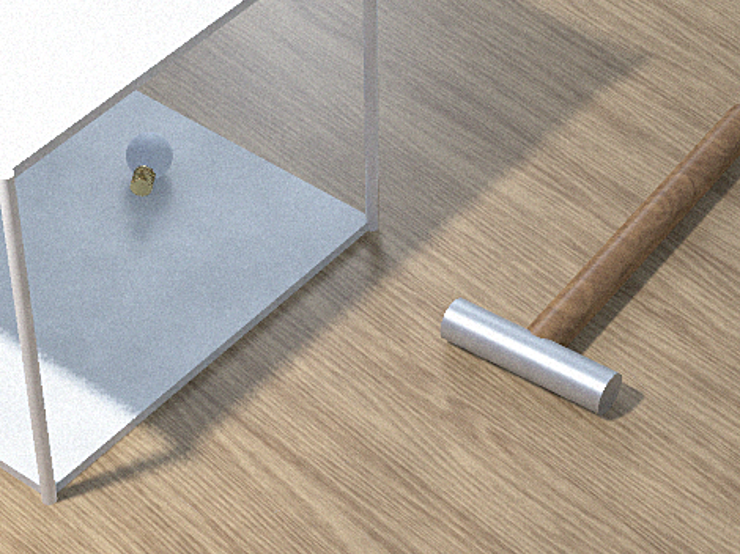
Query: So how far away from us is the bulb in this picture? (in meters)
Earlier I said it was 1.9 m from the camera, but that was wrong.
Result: 1.64 m.
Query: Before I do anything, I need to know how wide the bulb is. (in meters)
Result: 0.03 m.
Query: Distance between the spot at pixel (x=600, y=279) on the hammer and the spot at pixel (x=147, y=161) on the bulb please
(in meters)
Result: 0.3 m.
